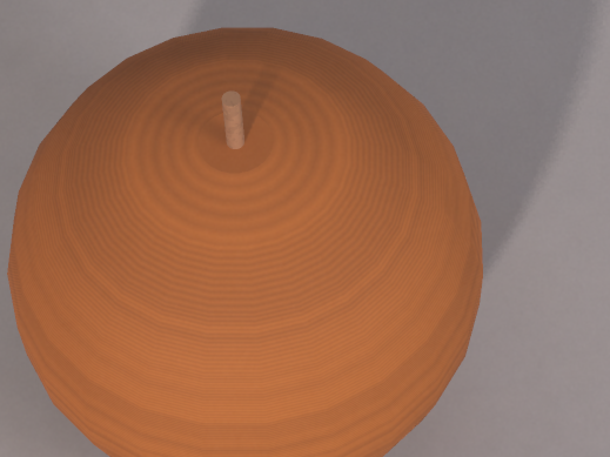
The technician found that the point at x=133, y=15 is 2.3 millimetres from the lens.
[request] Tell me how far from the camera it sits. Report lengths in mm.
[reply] It looks closer to 338 millimetres, so I'd double-check that 2.3 millimetres.
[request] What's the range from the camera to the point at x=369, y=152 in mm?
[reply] It's roughly 246 millimetres from the lens.
